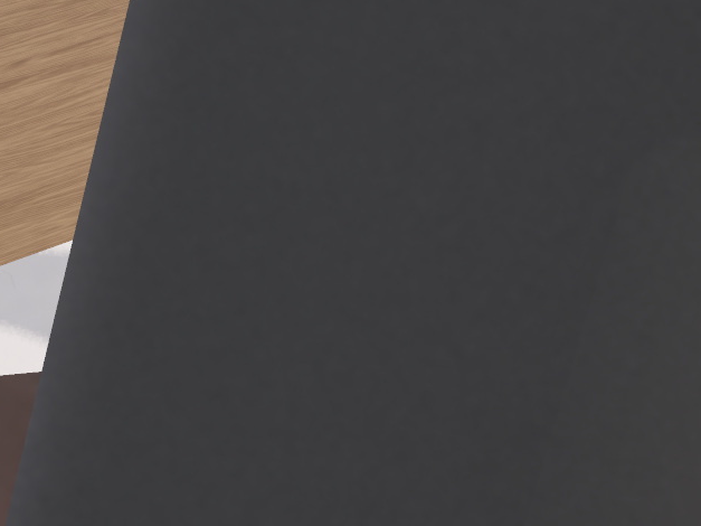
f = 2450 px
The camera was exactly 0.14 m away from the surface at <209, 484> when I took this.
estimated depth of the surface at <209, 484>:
0.14 m
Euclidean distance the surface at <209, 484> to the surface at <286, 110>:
0.02 m
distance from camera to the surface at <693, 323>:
0.13 m
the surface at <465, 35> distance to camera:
0.13 m
